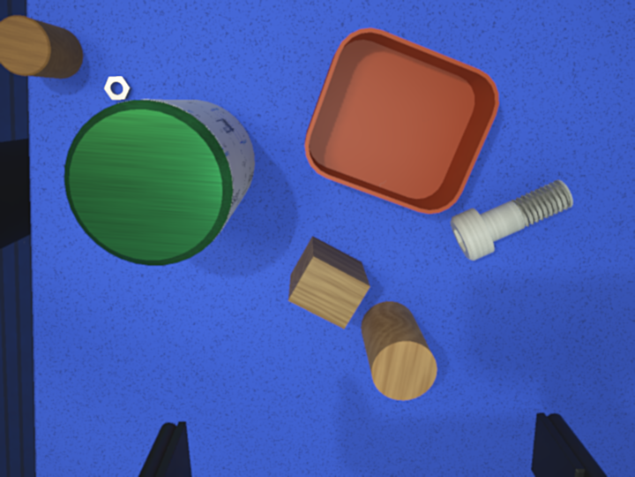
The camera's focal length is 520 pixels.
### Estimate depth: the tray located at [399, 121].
Somewhere near 326mm.

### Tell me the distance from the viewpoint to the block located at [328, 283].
Estimated at 305mm.

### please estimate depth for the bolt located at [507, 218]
I'd say 322mm.

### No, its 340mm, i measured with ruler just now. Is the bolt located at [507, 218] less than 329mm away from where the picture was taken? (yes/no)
no

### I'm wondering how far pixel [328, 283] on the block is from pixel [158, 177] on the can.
I get 128mm.

